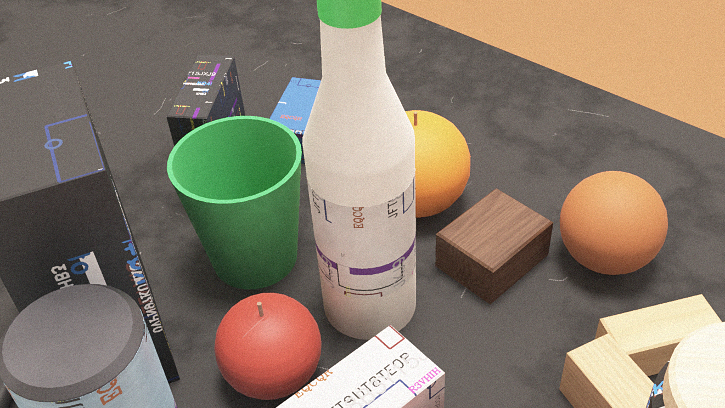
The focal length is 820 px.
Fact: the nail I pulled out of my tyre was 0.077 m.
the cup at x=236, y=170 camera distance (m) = 0.556
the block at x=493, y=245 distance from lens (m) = 0.52
